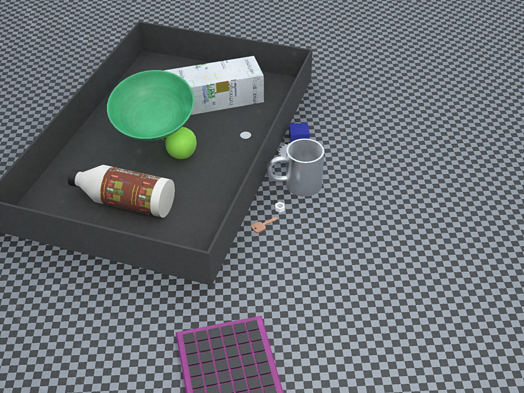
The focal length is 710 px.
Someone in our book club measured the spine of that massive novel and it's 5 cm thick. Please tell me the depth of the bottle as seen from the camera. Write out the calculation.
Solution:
Actual span ≈ 19.0 cm
Edges: (68, 175), (172, 200)
Span in pixels = √((172 − 68)² + (200 − 175)²) = 107 px
Distance from the camera = focal length × actual span / span in pixels = 710 × 19.0 / 107 = 126.1 cm
